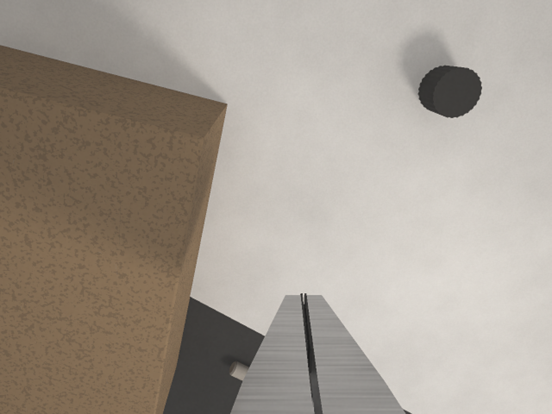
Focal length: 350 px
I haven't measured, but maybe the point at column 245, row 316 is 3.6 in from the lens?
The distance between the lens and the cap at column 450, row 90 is 5.8 in.
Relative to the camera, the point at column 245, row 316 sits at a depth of 8.5 in.
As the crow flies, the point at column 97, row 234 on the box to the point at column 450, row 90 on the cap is 5.8 in.
